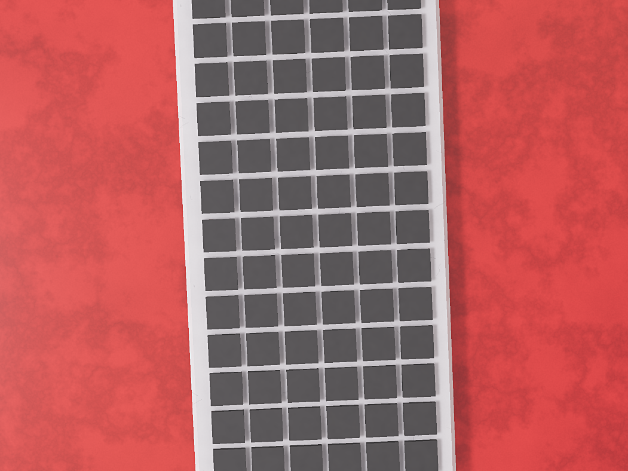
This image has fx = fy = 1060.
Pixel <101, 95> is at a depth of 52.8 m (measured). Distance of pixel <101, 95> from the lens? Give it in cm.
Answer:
That 52.8 m doesn't fit this picture. I'd estimate 52.8 centimeters.
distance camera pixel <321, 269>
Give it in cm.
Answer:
Close to 51.9 centimeters.
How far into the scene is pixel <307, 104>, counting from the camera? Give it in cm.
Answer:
Depth: 51.5 centimeters.
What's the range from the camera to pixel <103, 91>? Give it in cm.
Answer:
About 52.8 centimeters from the camera.
